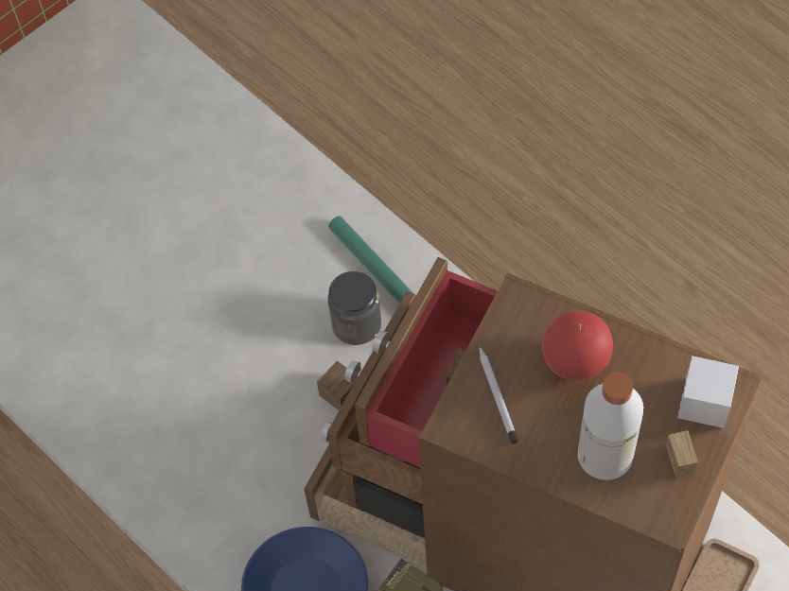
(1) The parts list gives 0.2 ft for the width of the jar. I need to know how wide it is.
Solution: 0.2 ft
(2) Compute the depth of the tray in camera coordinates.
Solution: 6.2 ft
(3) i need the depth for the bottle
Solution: 4.7 ft
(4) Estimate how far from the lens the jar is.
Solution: 6.3 ft
